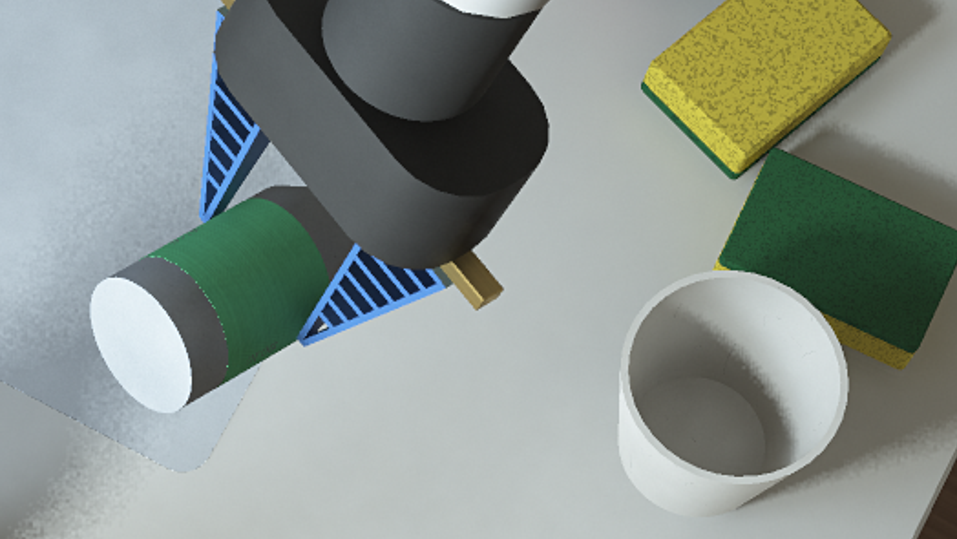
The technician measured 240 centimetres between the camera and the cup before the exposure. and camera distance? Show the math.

Distance from the camera: about 240.0 cm (from the question)
Answer: 240.0 cm
